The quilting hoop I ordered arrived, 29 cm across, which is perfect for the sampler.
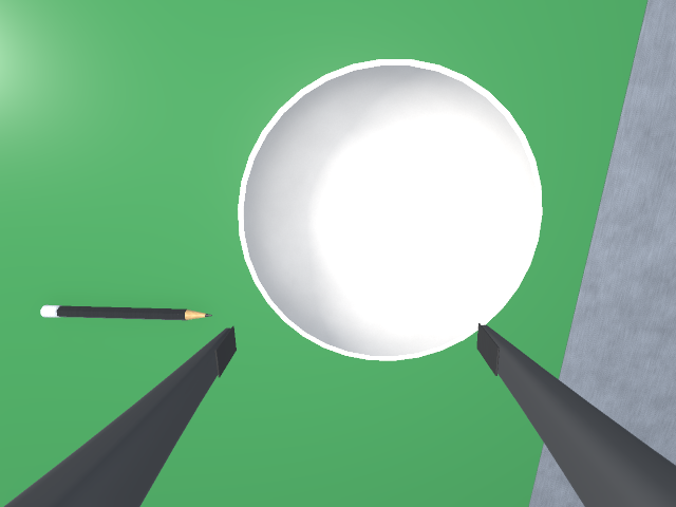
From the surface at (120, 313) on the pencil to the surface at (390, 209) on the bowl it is 21.6 cm.
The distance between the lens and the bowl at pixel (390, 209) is 25.6 cm.
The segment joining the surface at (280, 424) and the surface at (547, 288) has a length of 23.9 cm.
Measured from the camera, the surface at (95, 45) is 24 cm away.
